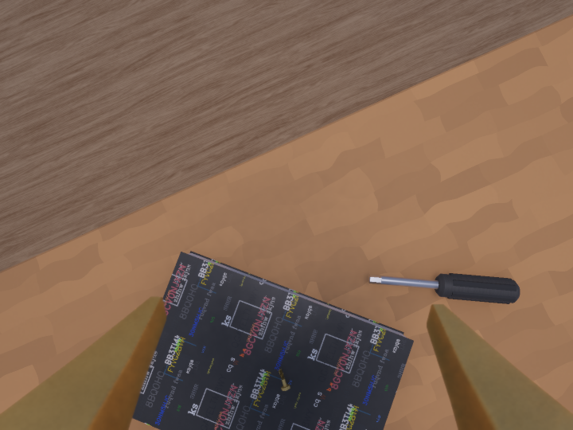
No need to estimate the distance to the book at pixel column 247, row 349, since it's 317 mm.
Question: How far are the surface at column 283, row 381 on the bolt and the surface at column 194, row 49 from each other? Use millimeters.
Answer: ~1127 mm

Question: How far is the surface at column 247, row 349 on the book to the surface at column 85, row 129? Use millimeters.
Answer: ~1109 mm

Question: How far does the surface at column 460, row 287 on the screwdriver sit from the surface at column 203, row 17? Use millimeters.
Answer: ~1173 mm

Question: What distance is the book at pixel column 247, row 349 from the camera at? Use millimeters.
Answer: 317 mm

